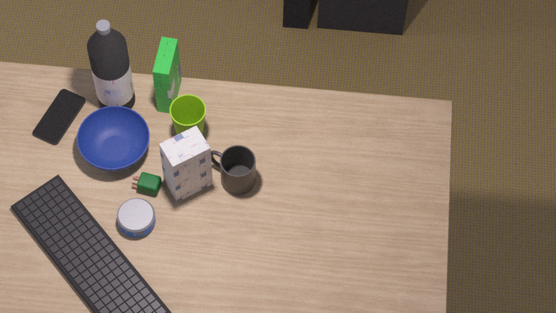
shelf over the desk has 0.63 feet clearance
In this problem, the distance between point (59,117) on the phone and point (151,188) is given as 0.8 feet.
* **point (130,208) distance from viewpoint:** 7.4 feet.
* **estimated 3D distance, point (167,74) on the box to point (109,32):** 0.4 feet.
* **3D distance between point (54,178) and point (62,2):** 3.8 feet.
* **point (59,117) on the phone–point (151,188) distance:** 0.8 feet.
